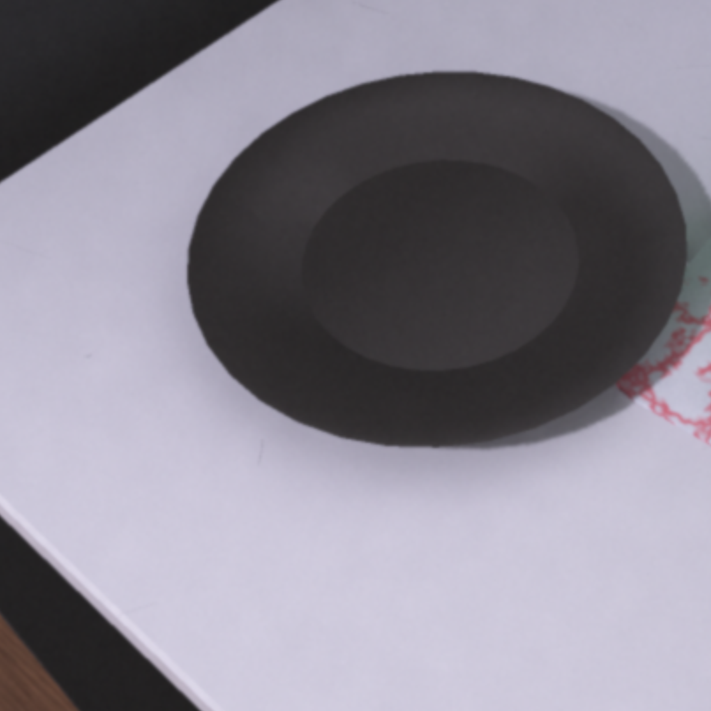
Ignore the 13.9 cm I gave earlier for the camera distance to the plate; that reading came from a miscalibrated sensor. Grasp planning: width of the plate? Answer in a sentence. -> Edge to edge, the plate spans 19 cm.
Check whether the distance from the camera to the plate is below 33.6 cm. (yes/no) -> No.
